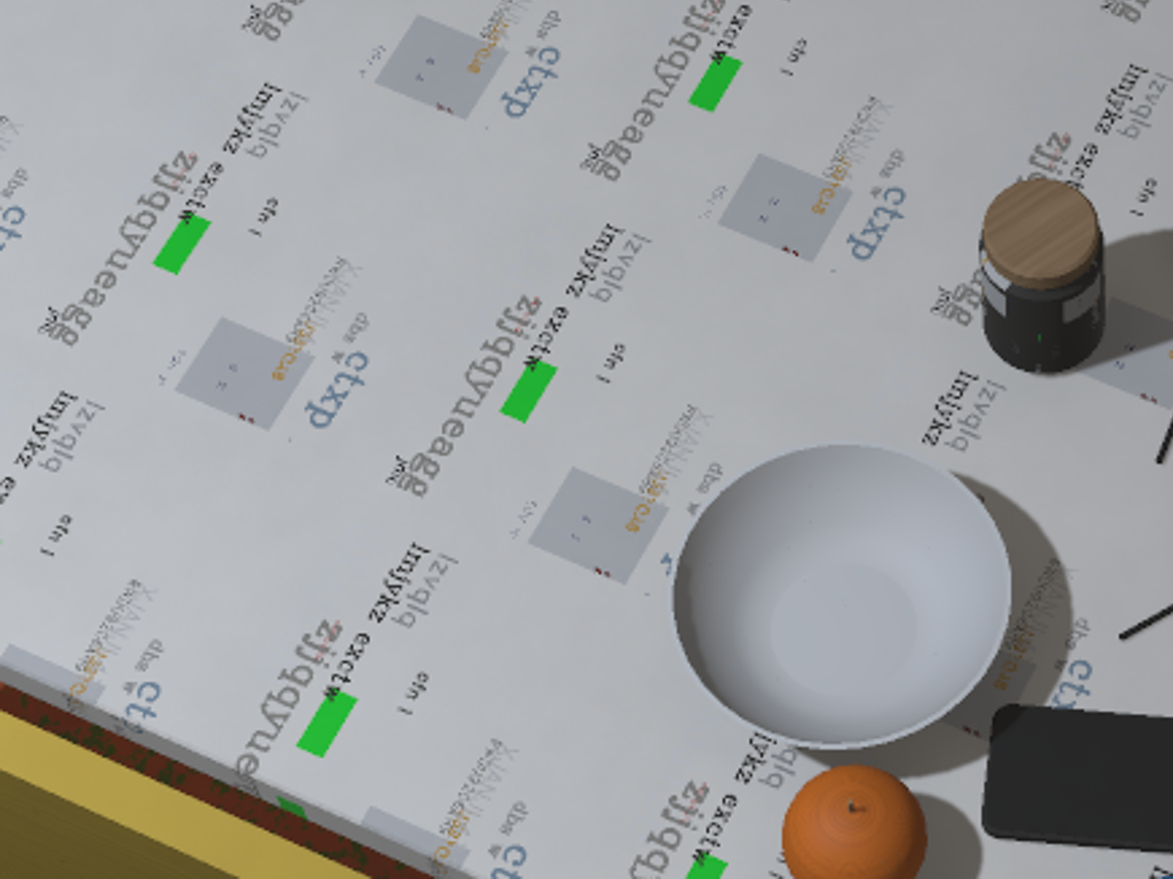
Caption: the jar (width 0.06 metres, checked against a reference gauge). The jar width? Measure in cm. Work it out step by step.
True size ≈ 6.0 cm (from the question)
Answer: 6.0 cm
